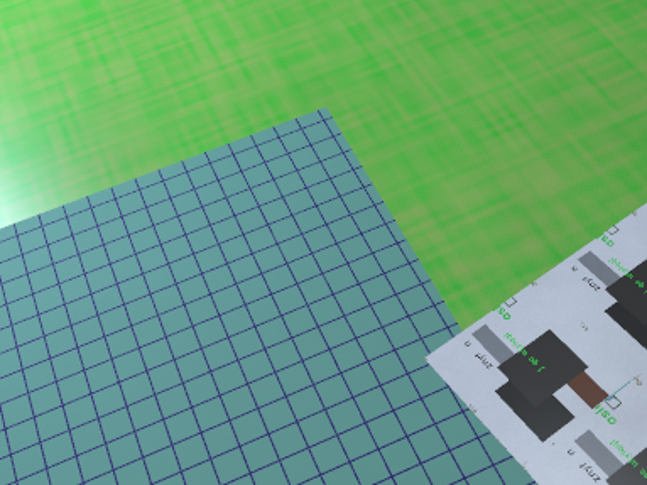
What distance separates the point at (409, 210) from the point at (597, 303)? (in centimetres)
8.2
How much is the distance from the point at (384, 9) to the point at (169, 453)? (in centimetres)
23.9
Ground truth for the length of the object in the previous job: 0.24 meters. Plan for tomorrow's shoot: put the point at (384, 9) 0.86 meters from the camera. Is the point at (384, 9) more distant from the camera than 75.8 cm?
No
